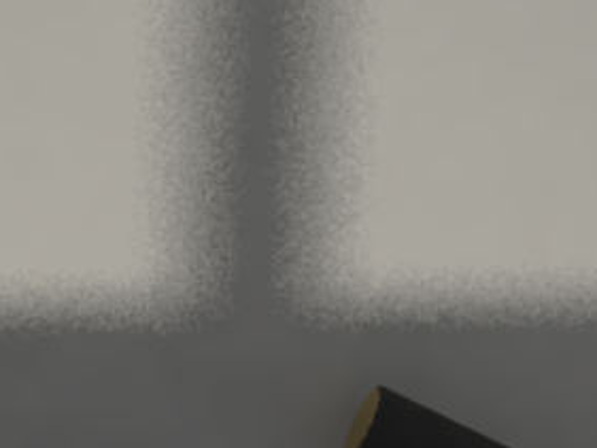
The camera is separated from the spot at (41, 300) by 5.3 in.
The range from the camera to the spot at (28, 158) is 5.4 in.
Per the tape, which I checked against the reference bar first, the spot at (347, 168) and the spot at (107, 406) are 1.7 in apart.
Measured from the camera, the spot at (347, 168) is 5.7 in away.
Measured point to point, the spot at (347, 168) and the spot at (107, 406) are 1.7 in apart.
